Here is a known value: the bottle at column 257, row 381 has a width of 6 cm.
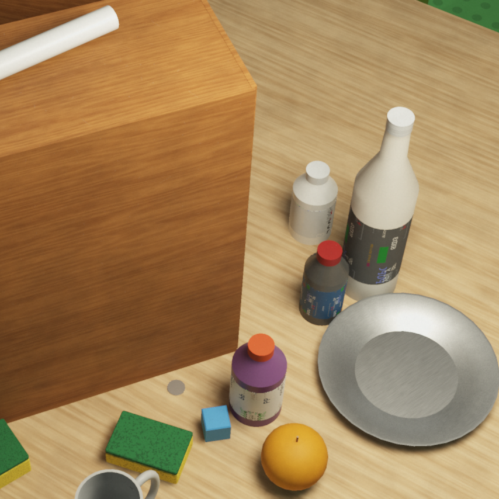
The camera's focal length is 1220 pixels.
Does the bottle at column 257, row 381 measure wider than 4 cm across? Yes
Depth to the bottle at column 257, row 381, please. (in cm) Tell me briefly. The depth is 133 cm.
